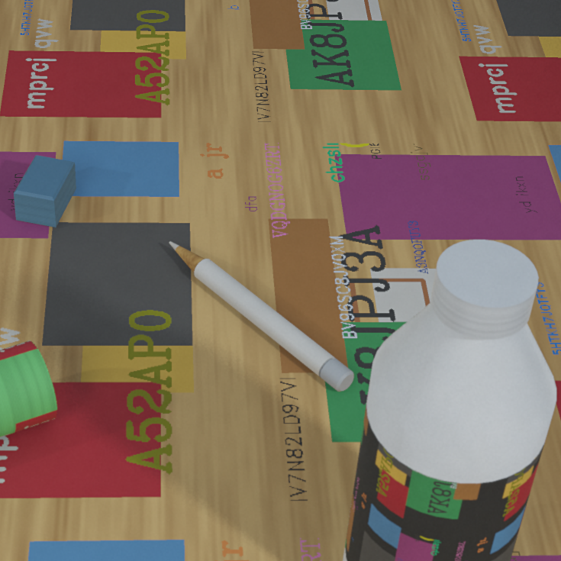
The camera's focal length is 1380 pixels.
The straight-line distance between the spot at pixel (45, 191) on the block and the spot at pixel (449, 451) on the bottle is 28.5 centimetres.
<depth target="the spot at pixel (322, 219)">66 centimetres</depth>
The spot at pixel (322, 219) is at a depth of 66 centimetres.
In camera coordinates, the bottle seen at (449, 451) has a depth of 41.8 centimetres.
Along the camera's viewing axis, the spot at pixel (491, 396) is 41.3 centimetres out.
